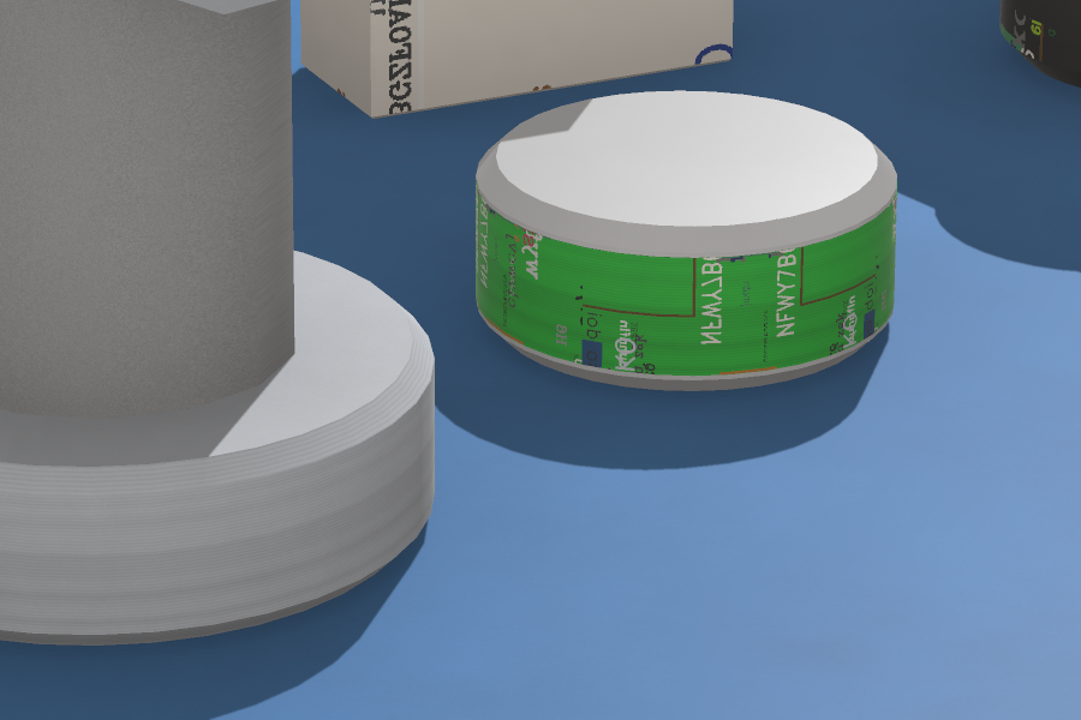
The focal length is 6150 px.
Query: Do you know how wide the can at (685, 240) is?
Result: 0.08 m
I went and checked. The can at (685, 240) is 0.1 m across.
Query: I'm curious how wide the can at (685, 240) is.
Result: 0.1 m
